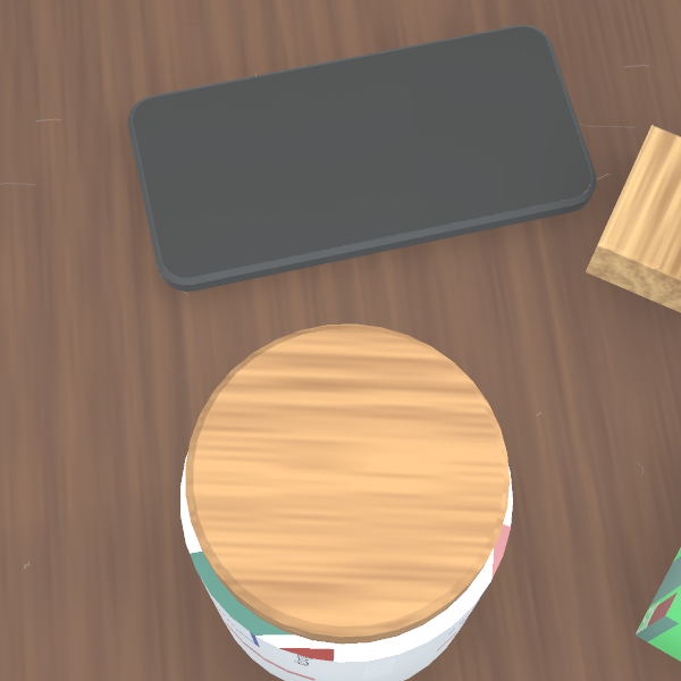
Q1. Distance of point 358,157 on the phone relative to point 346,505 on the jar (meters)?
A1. 0.172

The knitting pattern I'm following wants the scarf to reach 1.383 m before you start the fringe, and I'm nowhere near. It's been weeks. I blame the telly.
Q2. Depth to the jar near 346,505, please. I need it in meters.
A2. 0.277

